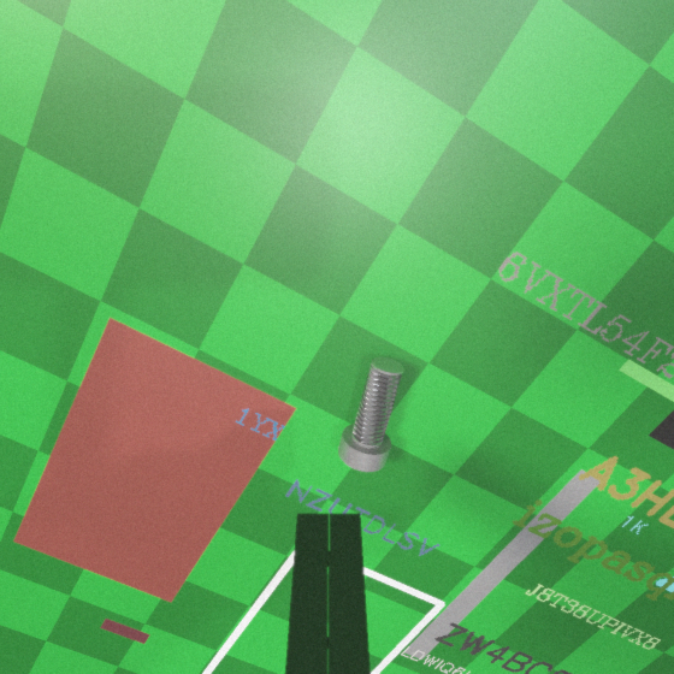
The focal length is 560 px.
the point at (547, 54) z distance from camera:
105 millimeters.
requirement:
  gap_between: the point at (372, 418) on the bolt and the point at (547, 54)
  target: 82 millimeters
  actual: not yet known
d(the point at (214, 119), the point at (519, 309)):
78 millimeters.
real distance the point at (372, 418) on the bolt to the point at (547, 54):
83 millimeters.
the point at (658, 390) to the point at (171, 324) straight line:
119 millimeters.
